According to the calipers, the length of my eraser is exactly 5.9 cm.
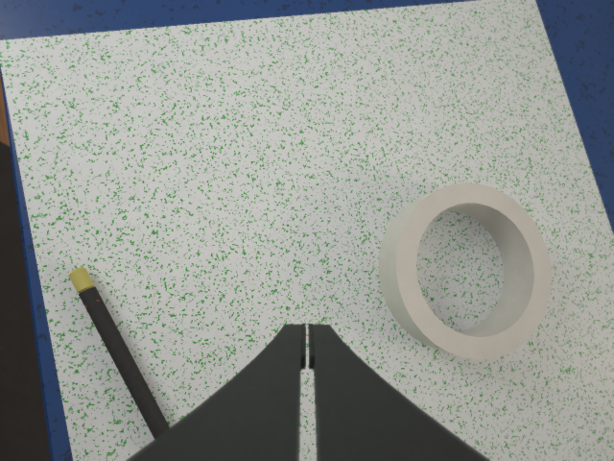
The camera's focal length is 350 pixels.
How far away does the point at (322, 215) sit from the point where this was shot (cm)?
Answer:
21.1 cm
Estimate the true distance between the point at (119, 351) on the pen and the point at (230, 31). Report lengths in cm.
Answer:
19.2 cm
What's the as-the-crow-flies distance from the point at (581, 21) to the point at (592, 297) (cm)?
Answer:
21.5 cm
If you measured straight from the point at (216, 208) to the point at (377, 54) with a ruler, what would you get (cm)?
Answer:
14.8 cm
